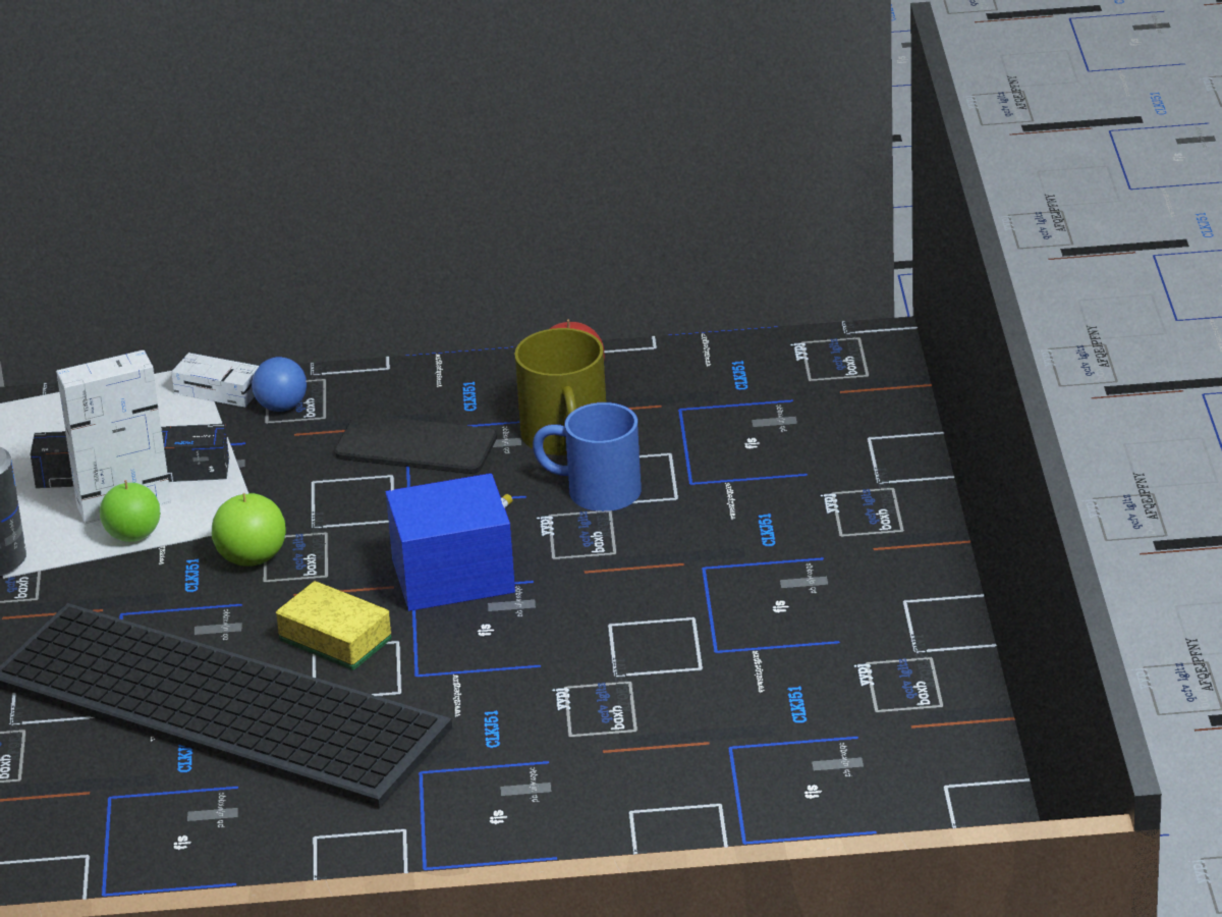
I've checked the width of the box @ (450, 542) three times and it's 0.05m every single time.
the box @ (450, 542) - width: 0.05m
